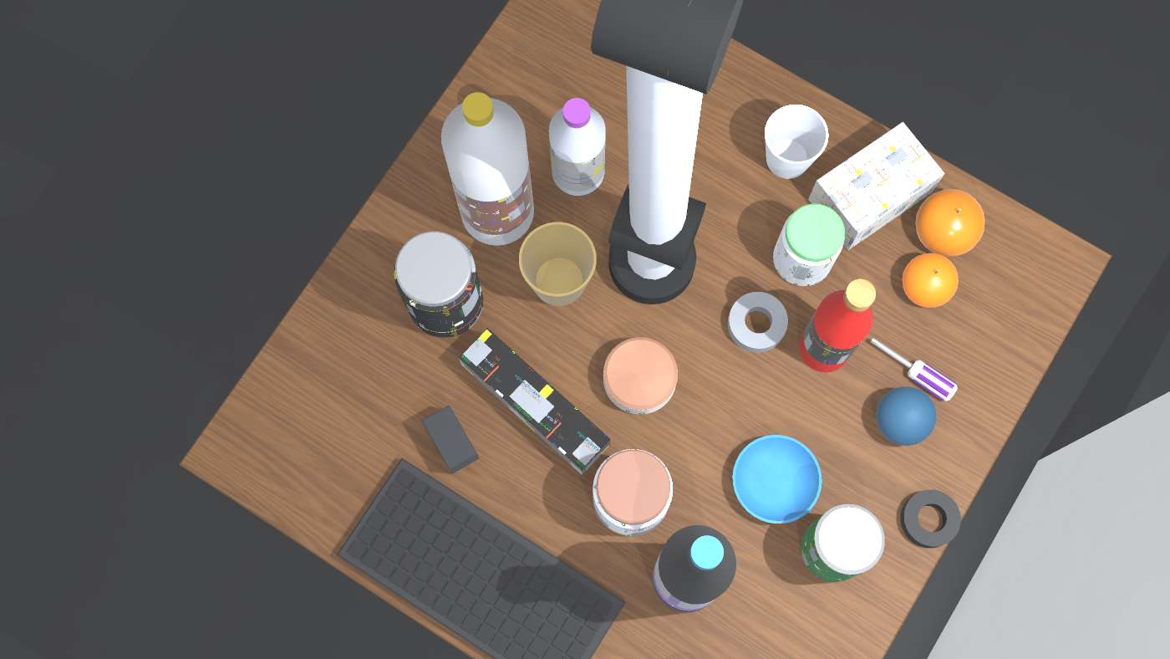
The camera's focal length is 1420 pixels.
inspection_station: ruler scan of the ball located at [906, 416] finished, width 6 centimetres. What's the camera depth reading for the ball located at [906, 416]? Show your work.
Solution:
Physical size = 6.0 cm (given)
Edge pixels: (885, 395), (927, 437)
Size in the image = sqrt((927 - 885)**2 + (437 - 395)**2) = 59 px
Distance = focal length * physical size / size in the image = 1420 * 6.0 / 59 = 144.4 cm
